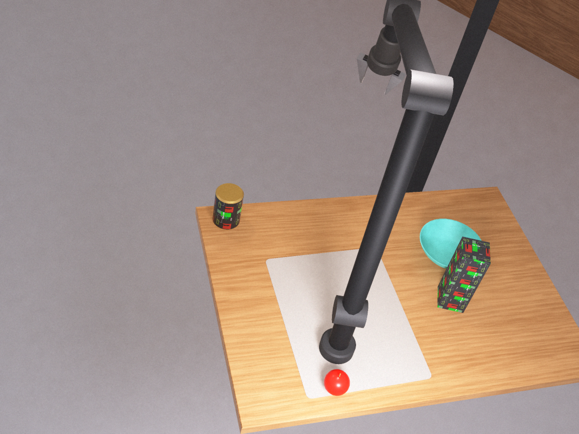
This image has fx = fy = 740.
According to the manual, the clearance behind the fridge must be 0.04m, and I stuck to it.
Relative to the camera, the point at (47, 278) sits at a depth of 2.91m.
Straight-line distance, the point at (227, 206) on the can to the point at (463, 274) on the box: 0.62m.
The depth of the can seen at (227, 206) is 1.91m.
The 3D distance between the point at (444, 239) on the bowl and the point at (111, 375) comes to 1.33m.
